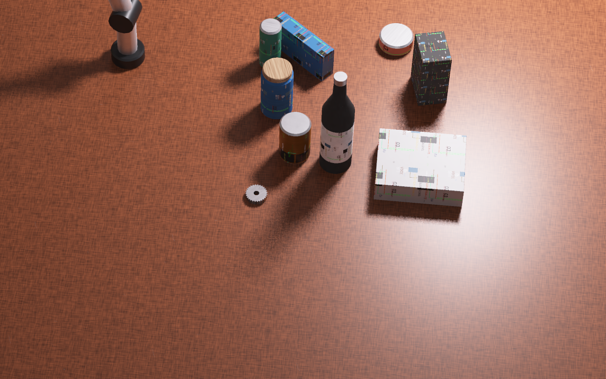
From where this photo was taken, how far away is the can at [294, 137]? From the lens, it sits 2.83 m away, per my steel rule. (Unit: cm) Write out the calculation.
Distance = 283.0 cm (given)
No estimate is needed, so the answer is 283.0 cm.
